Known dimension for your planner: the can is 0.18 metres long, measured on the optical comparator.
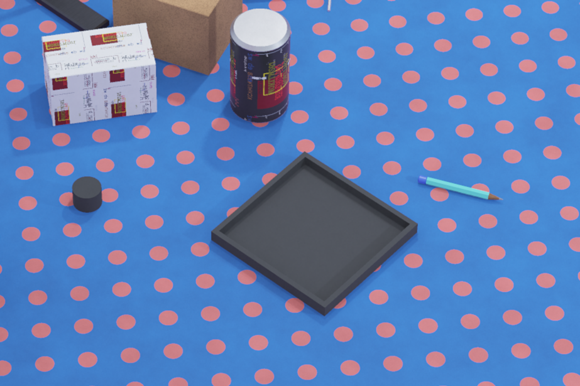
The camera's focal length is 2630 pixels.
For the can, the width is 0.09 metres.
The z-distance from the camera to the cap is 3.89 metres.
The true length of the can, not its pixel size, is 0.18 metres.
